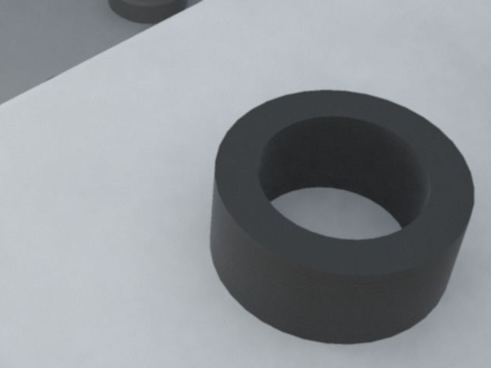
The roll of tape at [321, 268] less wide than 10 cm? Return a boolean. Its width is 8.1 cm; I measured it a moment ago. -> True
